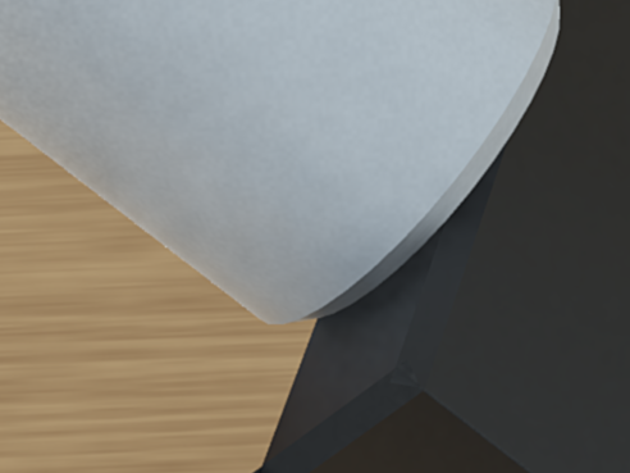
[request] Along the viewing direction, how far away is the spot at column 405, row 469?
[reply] 14 in
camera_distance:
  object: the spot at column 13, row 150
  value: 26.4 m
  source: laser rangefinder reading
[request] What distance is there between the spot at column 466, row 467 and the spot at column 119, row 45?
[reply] 2.2 in
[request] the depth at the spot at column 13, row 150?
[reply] I think there's been a mix-up: it looks like 26.4 in, not 26.4 m.
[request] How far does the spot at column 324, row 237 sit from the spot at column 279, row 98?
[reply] 0.7 in
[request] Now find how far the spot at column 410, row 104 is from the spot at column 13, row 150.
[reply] 12.5 in
